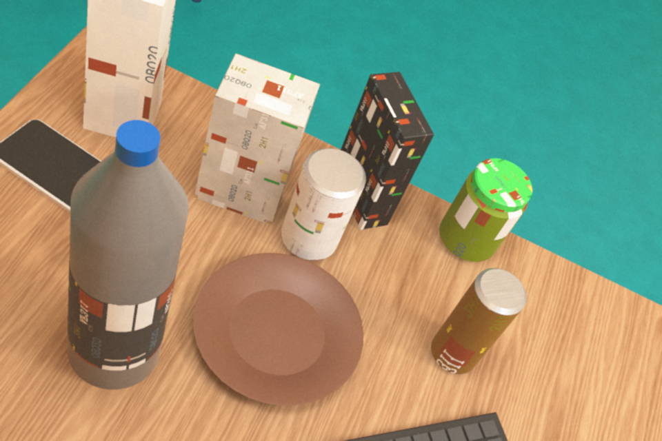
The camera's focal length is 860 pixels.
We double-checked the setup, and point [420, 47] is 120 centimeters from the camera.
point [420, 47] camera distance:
120 centimeters
